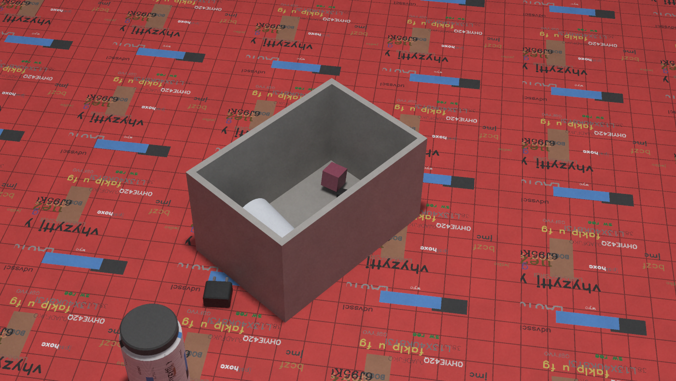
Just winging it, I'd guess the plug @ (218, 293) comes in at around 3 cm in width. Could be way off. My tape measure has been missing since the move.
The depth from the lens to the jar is 124 cm.
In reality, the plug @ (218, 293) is 4 cm wide.
